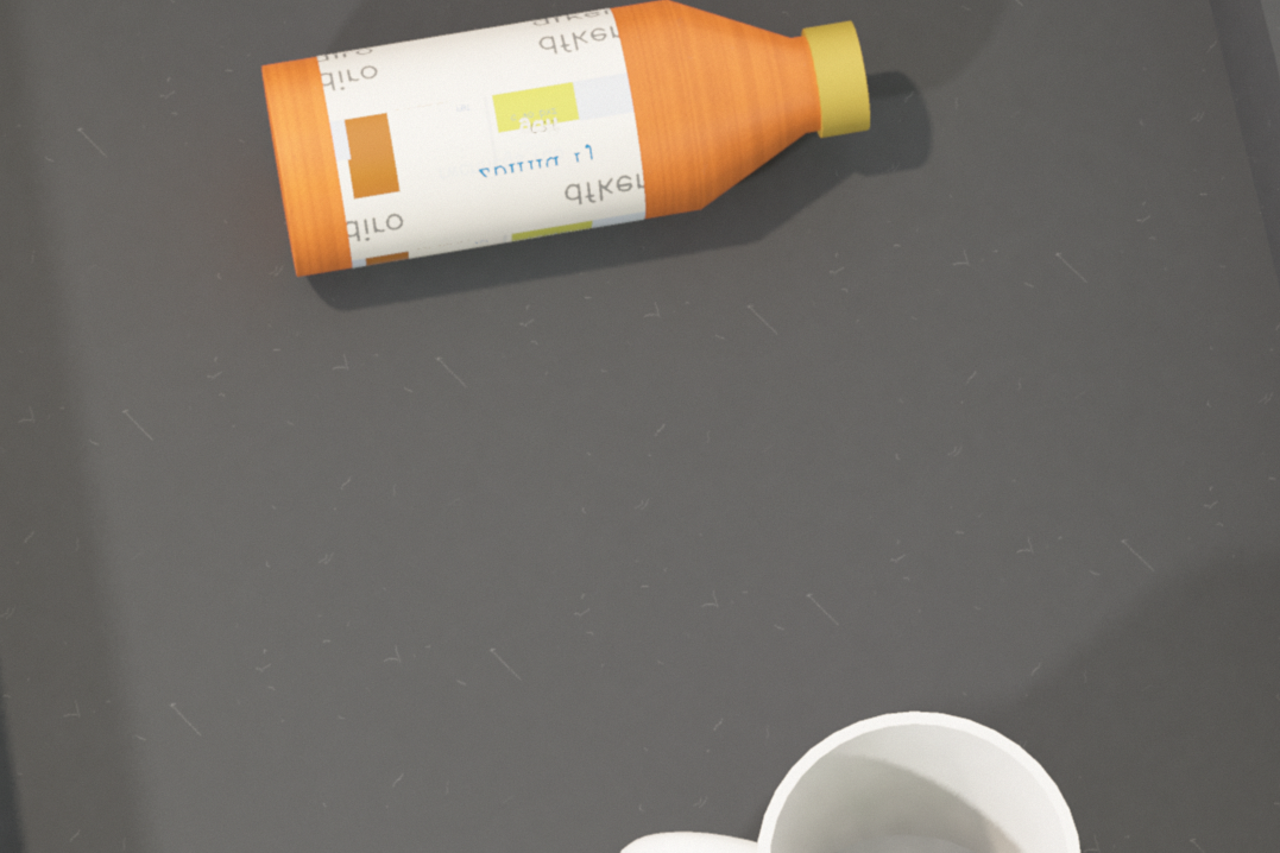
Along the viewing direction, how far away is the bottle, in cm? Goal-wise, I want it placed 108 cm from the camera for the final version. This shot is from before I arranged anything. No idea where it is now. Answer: 162 cm
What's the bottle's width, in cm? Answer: 6 cm
